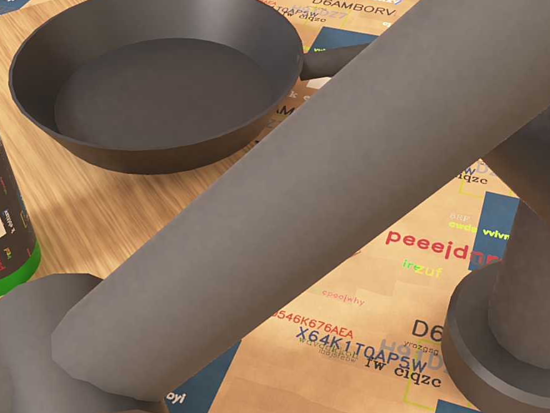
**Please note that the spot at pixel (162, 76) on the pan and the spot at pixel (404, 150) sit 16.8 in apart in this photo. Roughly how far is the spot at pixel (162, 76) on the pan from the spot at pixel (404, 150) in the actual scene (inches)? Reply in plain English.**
16.8 in

